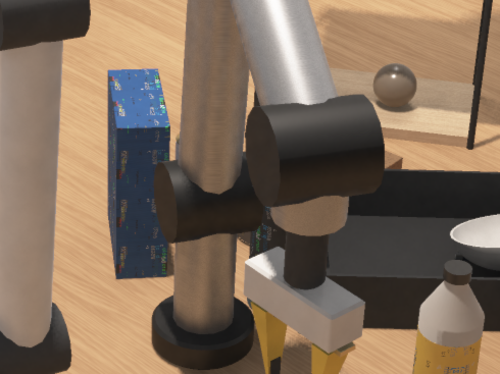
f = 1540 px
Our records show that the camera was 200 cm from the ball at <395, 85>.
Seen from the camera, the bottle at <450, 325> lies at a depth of 142 cm.
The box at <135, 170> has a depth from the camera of 162 cm.
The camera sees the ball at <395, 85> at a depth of 200 cm.
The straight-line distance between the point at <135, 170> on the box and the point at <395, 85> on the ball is 50 cm.
